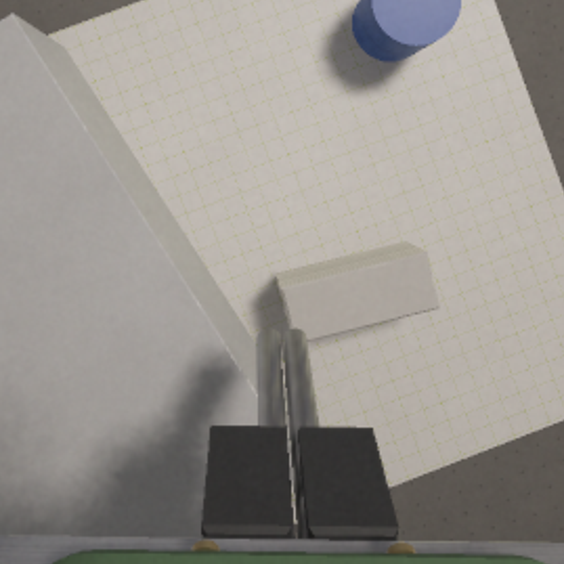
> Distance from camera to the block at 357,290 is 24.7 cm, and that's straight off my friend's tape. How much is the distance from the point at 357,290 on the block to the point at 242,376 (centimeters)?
I get 6.5 cm.
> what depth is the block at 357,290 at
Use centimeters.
I'll go with the given 24.7 cm.
